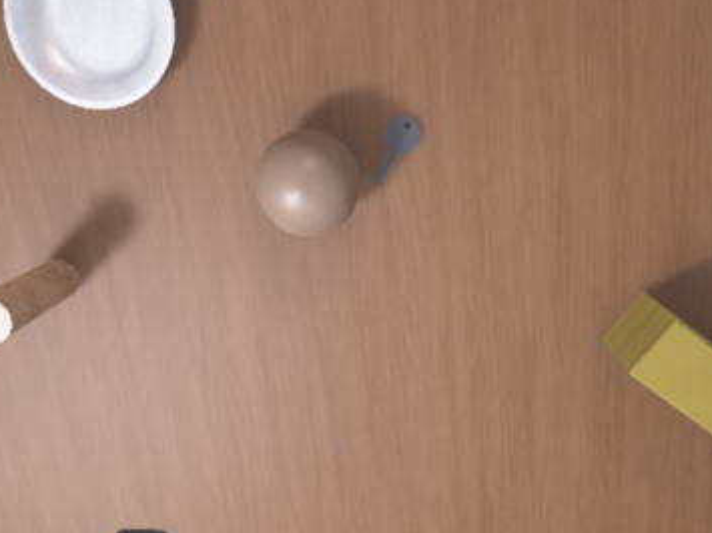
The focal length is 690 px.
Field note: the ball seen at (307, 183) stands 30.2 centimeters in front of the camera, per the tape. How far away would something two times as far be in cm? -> 60.4 centimeters
